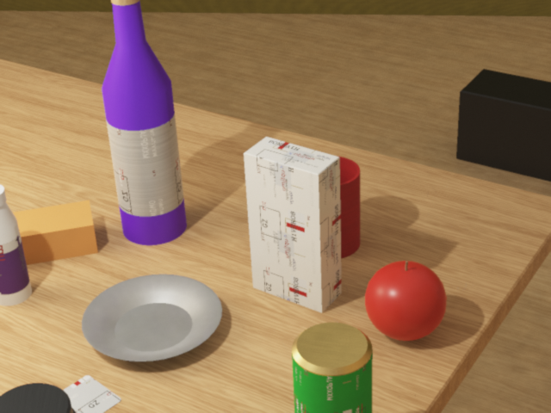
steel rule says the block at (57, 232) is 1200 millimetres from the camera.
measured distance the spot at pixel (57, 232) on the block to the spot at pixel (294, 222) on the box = 304 millimetres
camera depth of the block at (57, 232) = 1200 millimetres
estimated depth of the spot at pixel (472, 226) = 1239 millimetres
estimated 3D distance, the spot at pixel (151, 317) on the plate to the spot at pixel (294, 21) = 3402 millimetres
